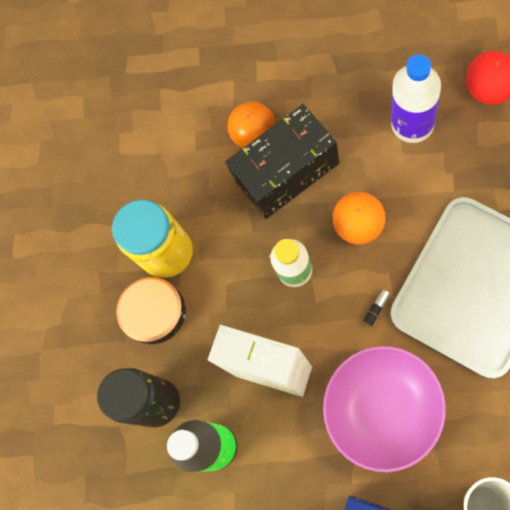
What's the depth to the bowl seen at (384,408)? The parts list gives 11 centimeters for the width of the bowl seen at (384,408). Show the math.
Actual size ≈ 11.0 cm (as stated)
Opposite edges: (340, 365), (427, 452)
Apparent size = √((427 − 340)² + (452 − 365)²) = 123 px
Focal length ≈ 760 px
Distance from the camera = focal length × actual size ÷ apparent size = 760 × 11.0 ÷ 123 = 68.0 cm
